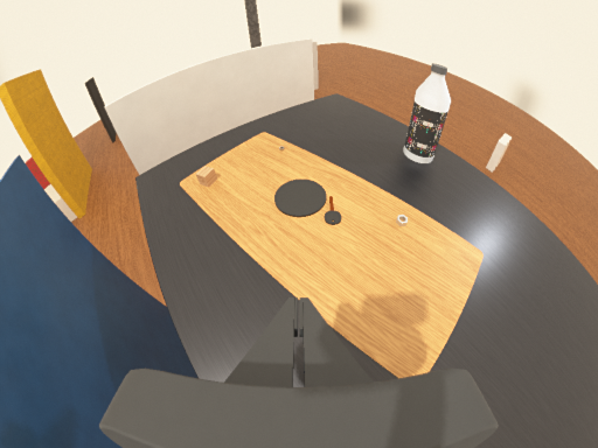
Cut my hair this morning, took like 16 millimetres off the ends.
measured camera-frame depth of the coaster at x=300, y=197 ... 384 millimetres
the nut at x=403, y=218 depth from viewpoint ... 345 millimetres
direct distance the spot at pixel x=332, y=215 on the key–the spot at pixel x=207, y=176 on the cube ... 235 millimetres
